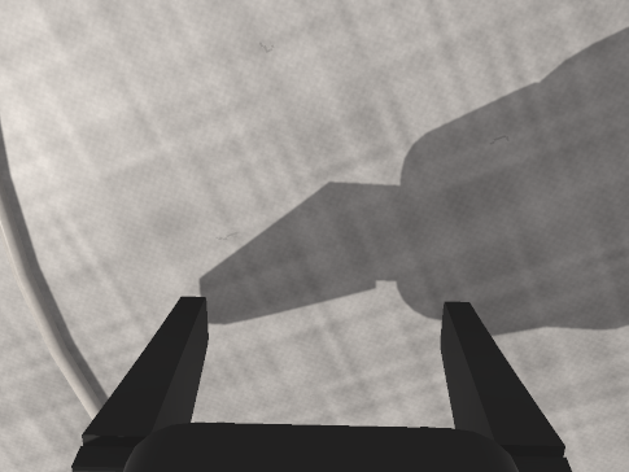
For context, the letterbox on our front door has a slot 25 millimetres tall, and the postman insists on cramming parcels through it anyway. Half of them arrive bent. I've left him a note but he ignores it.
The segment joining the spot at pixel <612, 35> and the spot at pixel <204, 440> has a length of 120 millimetres.
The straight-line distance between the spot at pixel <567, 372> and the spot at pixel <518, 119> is 74 millimetres.
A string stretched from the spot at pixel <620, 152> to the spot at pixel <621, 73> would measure 19 millimetres.
